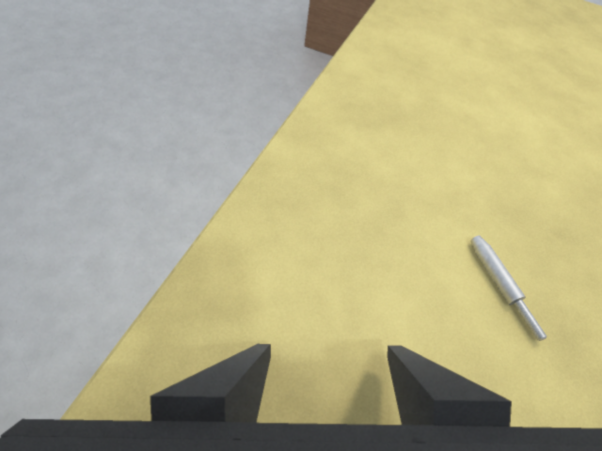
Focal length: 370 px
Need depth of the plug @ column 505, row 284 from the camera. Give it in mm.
160 mm.
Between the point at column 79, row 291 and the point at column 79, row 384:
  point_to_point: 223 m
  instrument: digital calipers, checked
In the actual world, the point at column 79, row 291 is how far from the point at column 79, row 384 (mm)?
It looks closer to 223 mm, so I'd double-check that 223 m.
